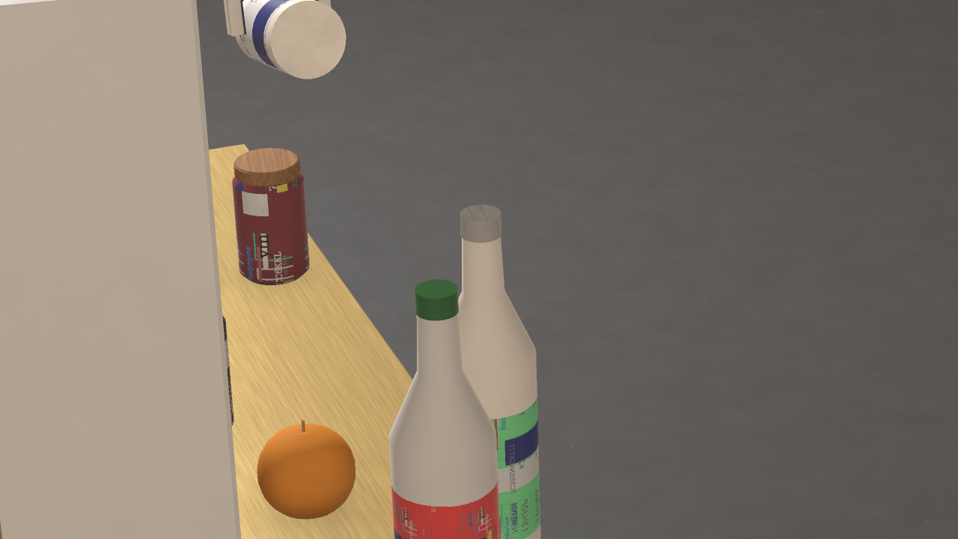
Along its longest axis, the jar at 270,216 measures 13 centimetres.
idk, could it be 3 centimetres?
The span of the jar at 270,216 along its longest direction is 13 centimetres.
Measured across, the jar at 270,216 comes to 7 centimetres.
